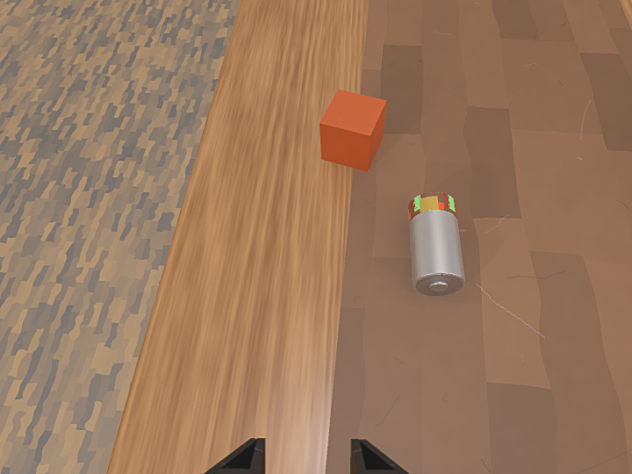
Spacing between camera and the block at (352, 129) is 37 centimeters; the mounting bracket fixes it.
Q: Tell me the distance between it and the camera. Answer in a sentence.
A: Measured from the camera, the block at (352, 129) is 37 centimeters away.
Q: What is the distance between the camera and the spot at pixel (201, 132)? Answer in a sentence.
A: The distance from the camera to the spot at pixel (201, 132) is 180 centimeters.
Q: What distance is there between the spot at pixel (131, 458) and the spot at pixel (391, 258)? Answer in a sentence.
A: The 3D distance between the spot at pixel (131, 458) and the spot at pixel (391, 258) comes to 22 centimeters.
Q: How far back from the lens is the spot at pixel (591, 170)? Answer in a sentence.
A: The distance between the lens and the spot at pixel (591, 170) is 39 centimeters.
